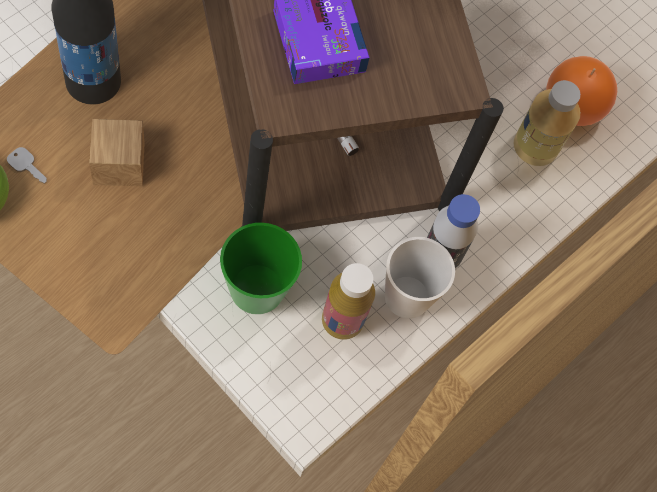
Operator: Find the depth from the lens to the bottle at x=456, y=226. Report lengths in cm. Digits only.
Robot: 113.3
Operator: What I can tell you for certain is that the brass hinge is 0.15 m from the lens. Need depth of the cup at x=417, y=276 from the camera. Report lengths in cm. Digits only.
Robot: 121.6
